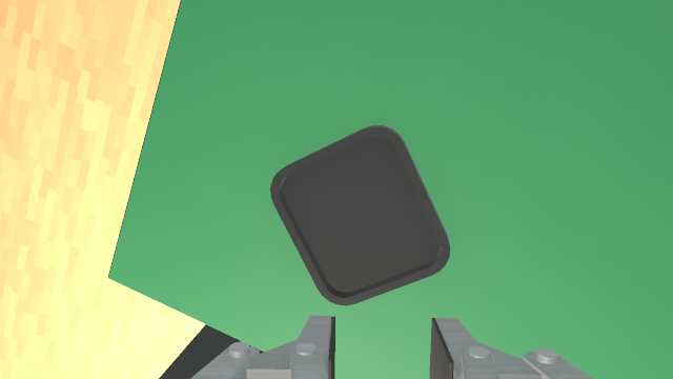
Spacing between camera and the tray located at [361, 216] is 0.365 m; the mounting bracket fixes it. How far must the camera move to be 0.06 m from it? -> 0.305 m.
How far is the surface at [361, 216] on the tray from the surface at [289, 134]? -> 0.088 m.
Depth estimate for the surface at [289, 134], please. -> 0.362 m.
